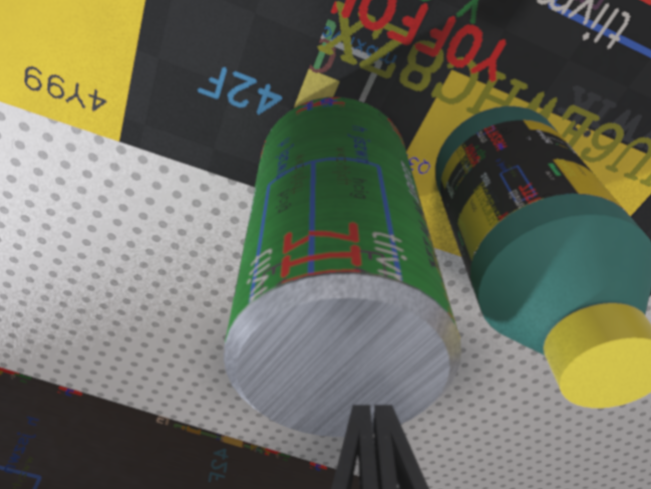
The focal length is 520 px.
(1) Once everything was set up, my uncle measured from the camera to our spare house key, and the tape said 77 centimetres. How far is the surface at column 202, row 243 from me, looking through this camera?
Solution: 27 centimetres
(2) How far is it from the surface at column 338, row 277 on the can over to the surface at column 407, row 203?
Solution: 5 centimetres
